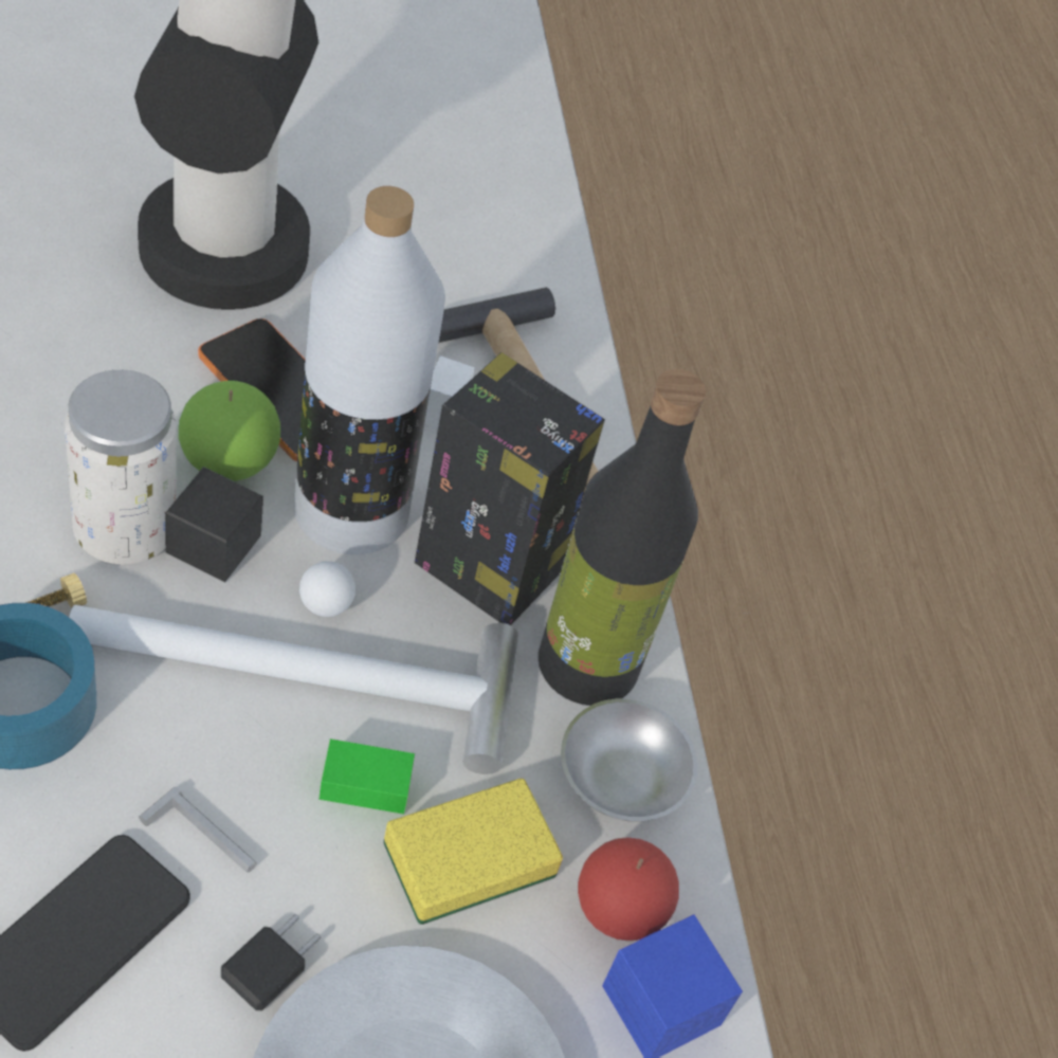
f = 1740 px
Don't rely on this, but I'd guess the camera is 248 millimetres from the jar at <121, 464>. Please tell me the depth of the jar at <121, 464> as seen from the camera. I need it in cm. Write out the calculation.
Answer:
True size ≈ 7.2 cm
Edges: (68, 466), (176, 466)
Apparent size = 176 - 68 = 108 px
Distance from the camera = focal length × true size / apparent size = 1740 × 7.2 / 108 = 116.0 cm
